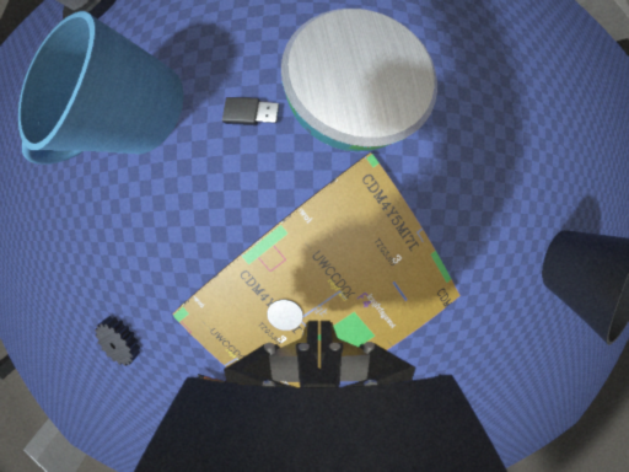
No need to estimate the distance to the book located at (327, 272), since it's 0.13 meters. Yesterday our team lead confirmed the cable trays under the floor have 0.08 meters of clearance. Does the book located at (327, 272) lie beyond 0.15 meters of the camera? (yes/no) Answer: No
